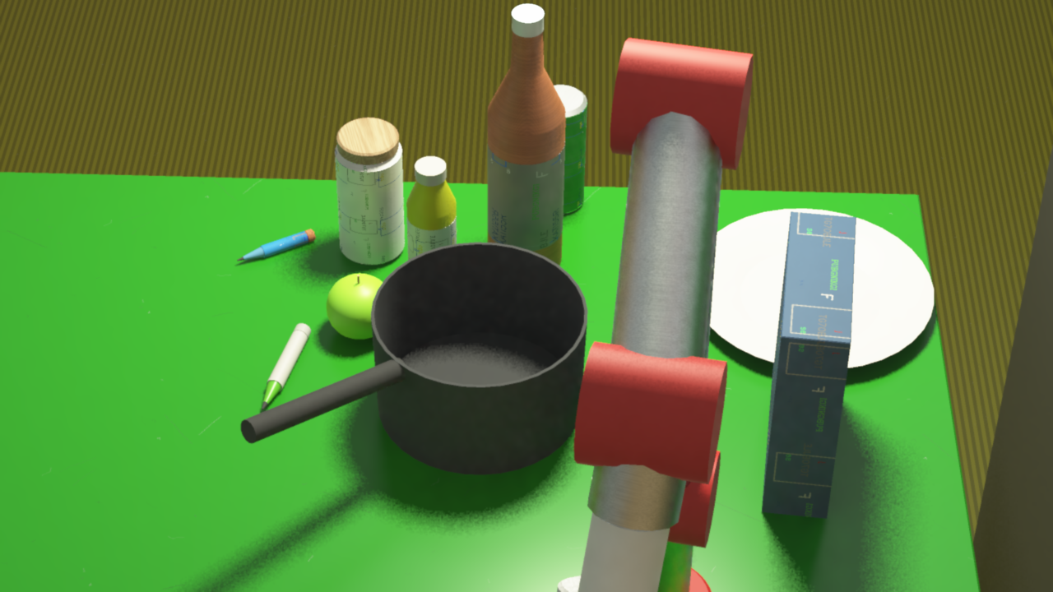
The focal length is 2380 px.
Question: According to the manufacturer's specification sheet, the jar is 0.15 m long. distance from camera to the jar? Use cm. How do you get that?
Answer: Physical size ≈ 15.0 cm (as stated)
Opposite edges: (367, 117), (372, 265)
Size in the image = √((372 - 367)² + (265 - 117)²) = 148 px
Distance from the camera = focal length · physical size / size in the image = 2380 · 15.0 / 148 = 241.2 cm
